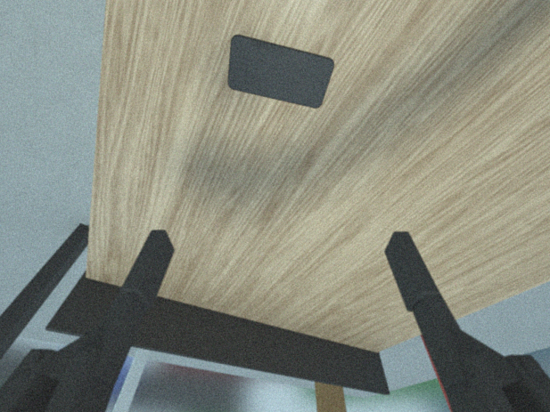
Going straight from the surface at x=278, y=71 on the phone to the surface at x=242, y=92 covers 6.3 centimeters.
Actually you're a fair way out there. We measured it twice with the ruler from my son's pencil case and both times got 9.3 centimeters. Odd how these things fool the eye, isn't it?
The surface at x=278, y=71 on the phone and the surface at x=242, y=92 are 9.3 centimeters apart.
